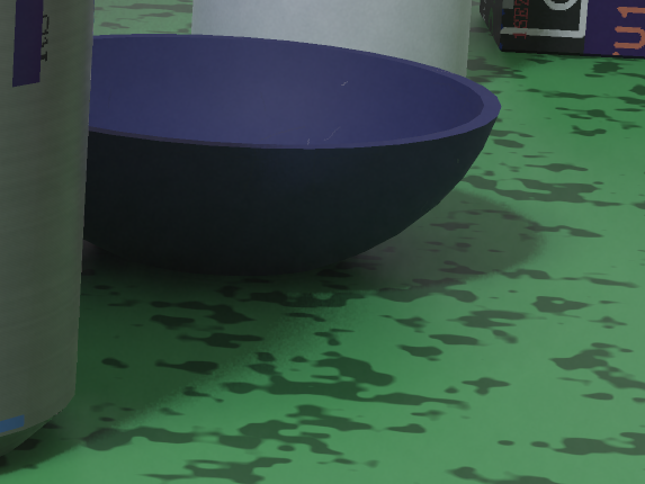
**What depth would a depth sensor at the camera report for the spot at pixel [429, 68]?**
Estimated at 645 millimetres.

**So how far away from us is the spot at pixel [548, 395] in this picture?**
Somewhere near 547 millimetres.

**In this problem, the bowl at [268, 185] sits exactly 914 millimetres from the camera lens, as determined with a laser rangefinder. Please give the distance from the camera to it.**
You said it's 914 millimetres.

